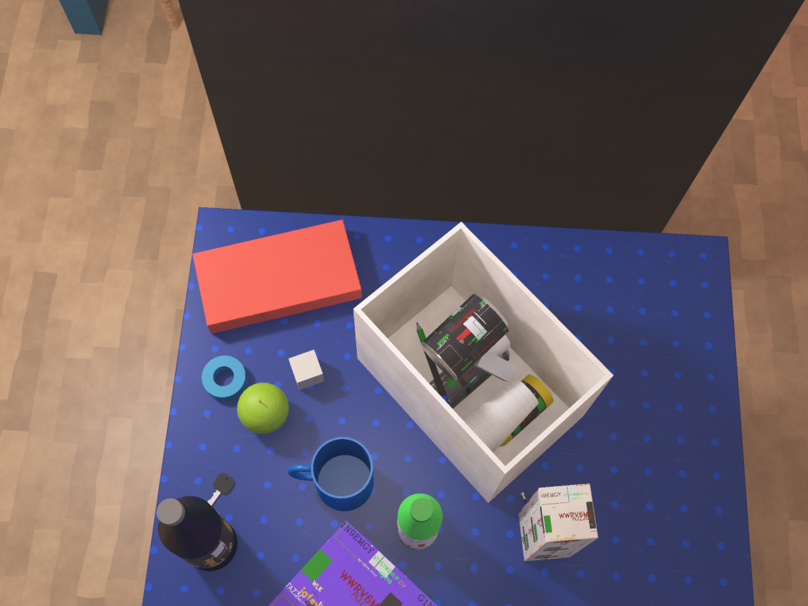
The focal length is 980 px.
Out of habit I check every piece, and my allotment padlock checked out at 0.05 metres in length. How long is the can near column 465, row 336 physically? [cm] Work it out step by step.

Distance from the camera ≈ 137.4 cm
Opposite edges: (436, 363), (495, 307)
Span in pixels = sqrt((495 - 436)^2 + (363 - 307)^2) = 81 px
Physical span = distance from the camera * span in pixels / focal length = 137.4 * 81 / 980 = 11.4 cm
